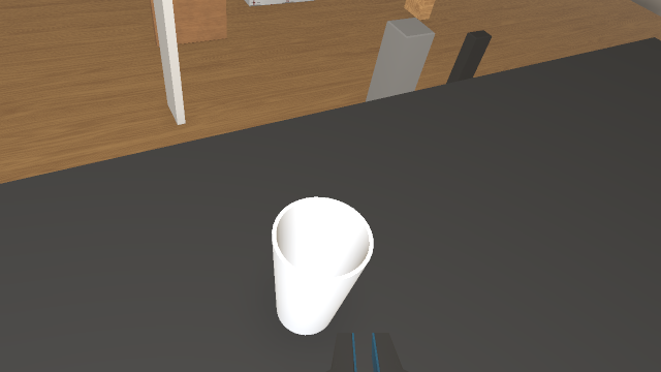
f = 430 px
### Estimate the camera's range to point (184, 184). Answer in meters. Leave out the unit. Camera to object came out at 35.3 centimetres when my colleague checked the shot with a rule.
0.353

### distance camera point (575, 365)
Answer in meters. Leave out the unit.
0.301

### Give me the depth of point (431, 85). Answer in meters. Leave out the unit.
1.811

